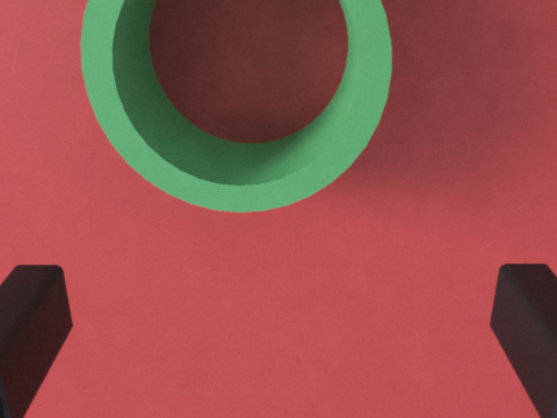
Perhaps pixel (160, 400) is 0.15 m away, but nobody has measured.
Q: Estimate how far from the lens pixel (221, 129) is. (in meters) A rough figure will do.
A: 0.24 m
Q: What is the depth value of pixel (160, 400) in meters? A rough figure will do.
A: 0.29 m
